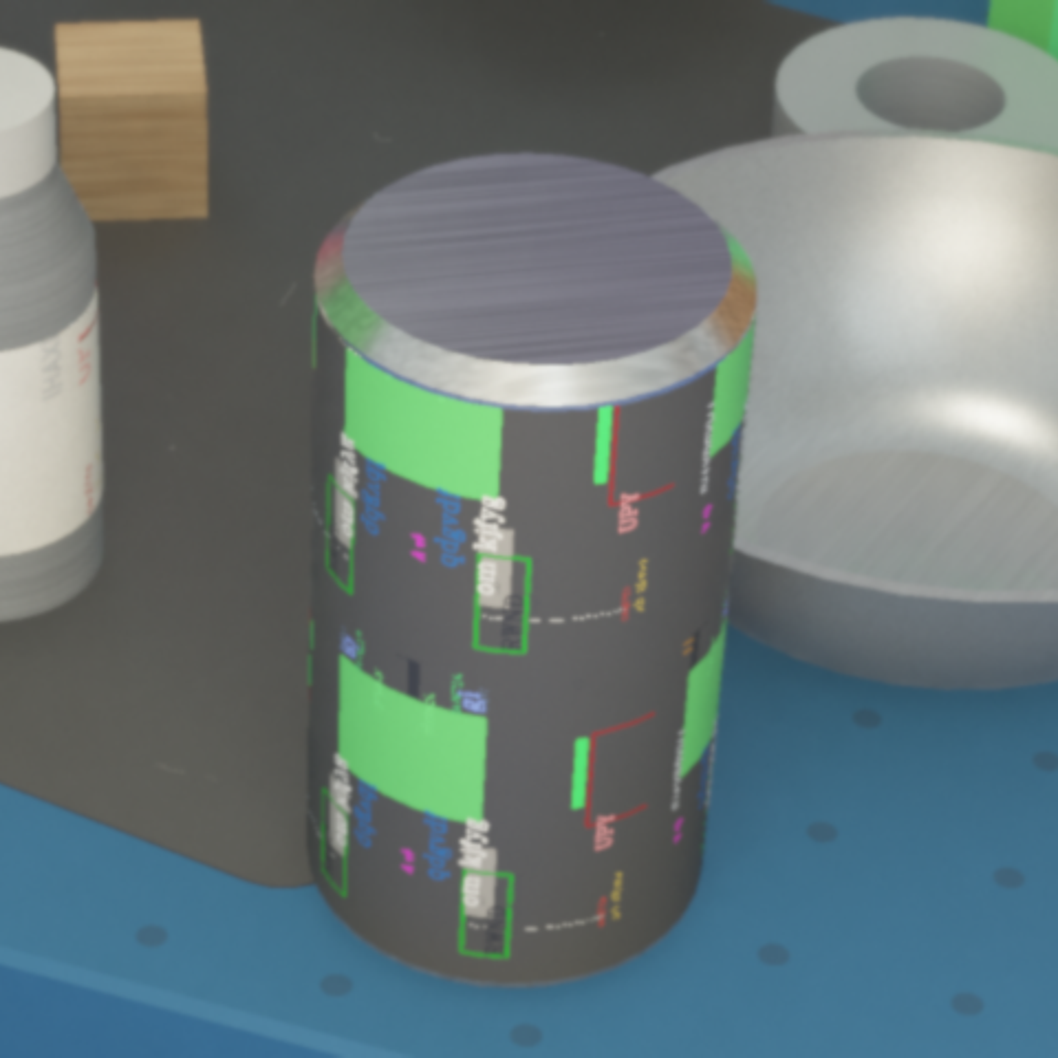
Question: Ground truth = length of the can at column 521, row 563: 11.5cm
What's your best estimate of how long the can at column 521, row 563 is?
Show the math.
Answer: Physical size = 11.5 cm (as stated)
No estimate is needed, so the answer is 11.5 cm.
